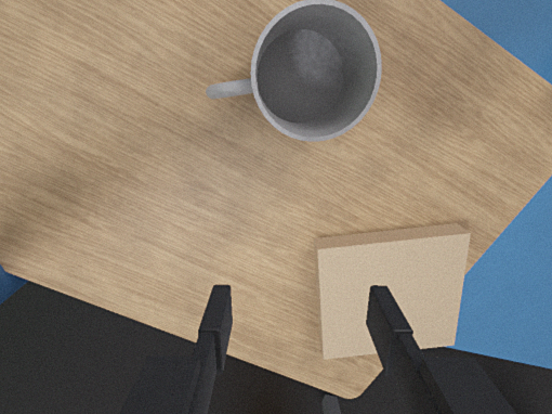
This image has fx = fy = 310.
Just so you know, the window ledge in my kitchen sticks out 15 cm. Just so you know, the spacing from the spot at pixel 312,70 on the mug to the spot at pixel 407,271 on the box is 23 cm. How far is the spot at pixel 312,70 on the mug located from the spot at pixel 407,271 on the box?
23 cm

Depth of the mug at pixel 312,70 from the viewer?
~28.4 cm

